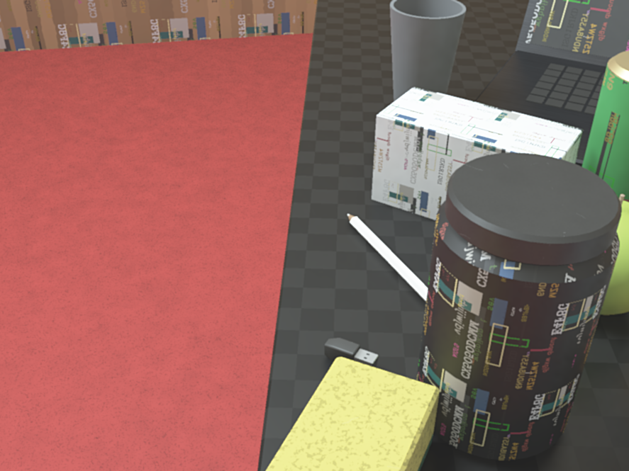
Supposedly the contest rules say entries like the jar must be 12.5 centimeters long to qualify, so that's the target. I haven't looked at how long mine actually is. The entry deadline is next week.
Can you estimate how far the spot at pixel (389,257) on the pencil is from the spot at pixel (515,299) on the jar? 20.5 centimeters
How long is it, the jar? 15.4 centimeters
